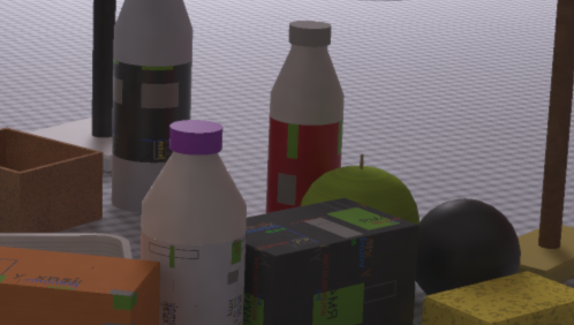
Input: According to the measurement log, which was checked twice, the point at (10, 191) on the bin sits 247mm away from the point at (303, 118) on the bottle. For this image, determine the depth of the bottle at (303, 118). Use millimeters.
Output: 1419mm
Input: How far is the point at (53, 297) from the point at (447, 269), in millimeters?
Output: 334mm
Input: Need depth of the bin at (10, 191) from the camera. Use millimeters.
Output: 1454mm
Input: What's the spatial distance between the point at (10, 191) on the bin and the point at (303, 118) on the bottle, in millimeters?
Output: 247mm
